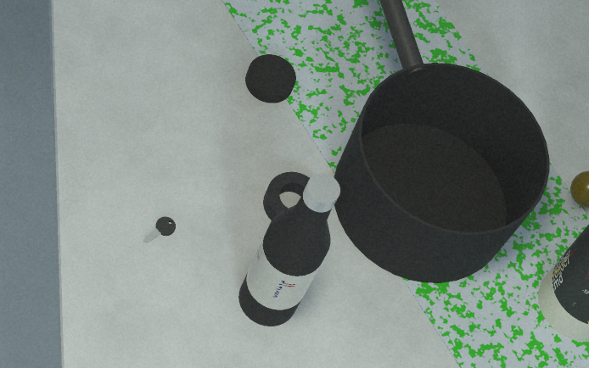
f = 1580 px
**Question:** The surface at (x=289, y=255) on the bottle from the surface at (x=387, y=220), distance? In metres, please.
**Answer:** The distance is about 0.15 m.

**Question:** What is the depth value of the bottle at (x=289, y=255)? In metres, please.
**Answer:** Looks like 1.44 m.

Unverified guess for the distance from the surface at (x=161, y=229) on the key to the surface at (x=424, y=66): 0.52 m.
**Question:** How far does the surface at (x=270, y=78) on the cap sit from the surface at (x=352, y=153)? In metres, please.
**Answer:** My estimate is 0.16 m.

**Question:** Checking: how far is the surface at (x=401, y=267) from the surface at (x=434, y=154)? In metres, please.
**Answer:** Straight line: 0.16 m.

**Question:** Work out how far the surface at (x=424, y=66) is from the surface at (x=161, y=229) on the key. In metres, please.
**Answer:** Looks like 0.32 m.

